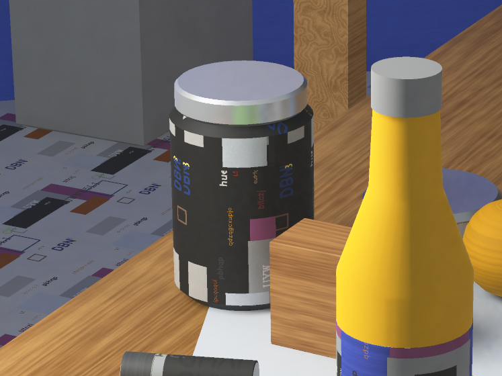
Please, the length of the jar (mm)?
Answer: 143 mm.
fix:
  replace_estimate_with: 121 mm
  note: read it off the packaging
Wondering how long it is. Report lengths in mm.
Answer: 121 mm.
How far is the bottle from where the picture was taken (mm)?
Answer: 816 mm.
